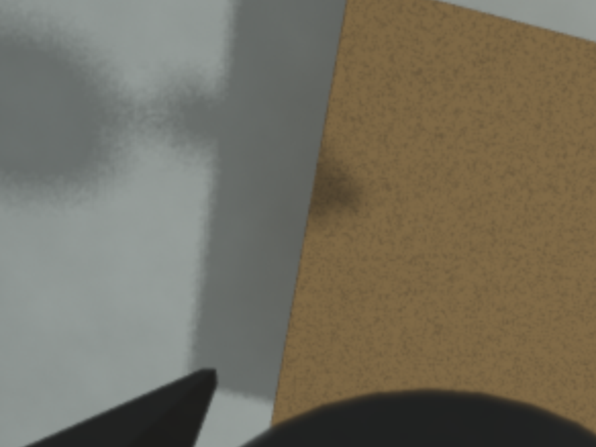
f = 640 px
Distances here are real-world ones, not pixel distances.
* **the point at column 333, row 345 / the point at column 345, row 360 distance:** 0.3 in
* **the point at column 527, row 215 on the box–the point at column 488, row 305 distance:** 1.5 in
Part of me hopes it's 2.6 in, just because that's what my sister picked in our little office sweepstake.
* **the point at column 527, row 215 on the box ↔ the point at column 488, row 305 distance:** 1.5 in
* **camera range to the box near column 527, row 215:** 8.7 in
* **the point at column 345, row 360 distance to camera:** 10 in
